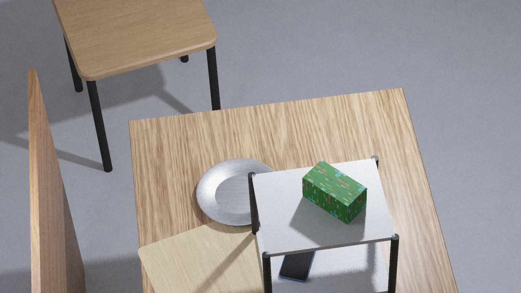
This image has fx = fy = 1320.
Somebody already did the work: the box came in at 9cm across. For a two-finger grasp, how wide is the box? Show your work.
Physical size: about 9.0 cm, as given
Answer: 9.0 cm
